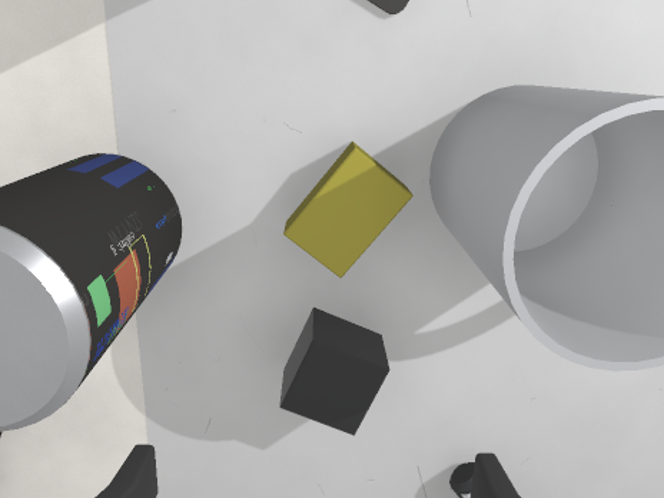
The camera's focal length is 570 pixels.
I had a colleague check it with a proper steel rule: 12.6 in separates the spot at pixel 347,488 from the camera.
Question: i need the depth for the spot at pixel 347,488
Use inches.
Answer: 12.6 in.

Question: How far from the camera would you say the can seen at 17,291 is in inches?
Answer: Approximately 5.9 in.

